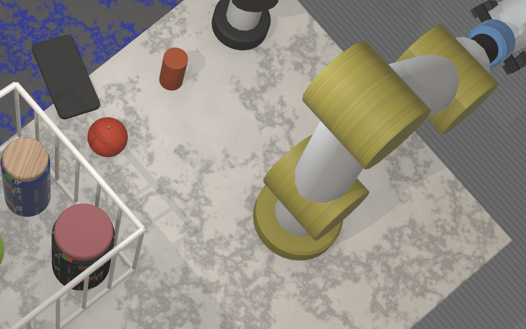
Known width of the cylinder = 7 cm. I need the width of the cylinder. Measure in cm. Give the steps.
Real span ≈ 7.0 cm (your figure)
There's nothing to calculate: the width is 7.0 cm.
